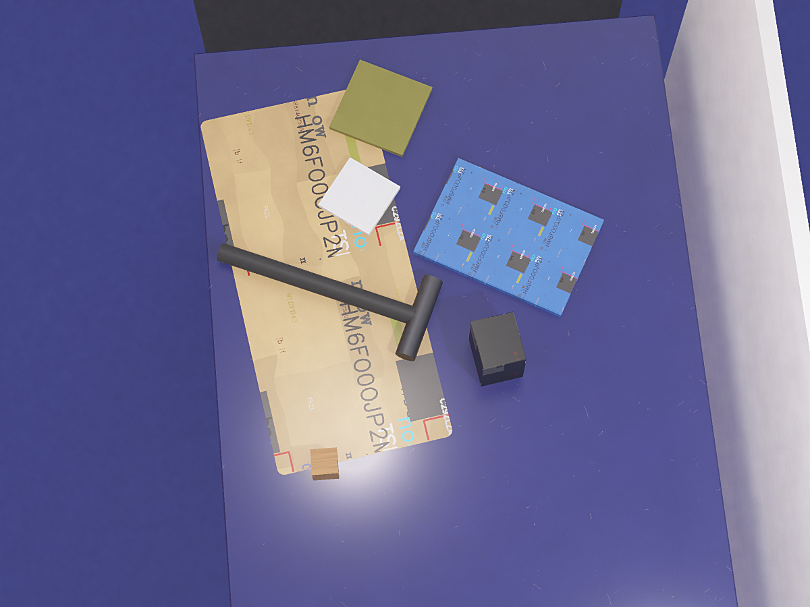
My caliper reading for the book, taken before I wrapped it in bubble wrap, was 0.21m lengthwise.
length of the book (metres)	0.21
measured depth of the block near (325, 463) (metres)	2.51
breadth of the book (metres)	0.14
